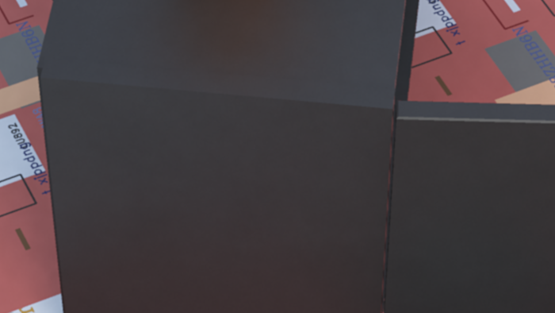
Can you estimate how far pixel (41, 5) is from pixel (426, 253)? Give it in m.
0.45 metres

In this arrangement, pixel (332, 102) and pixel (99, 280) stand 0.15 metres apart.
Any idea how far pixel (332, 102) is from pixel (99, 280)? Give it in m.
0.15 metres

